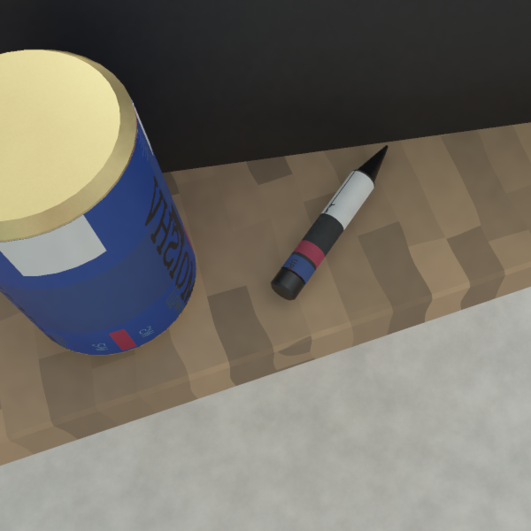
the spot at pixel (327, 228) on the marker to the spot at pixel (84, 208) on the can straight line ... 126 millimetres.
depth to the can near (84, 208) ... 217 millimetres.
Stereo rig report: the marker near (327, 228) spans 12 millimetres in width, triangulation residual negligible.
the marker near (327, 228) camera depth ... 312 millimetres.
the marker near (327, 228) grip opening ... 12 millimetres.
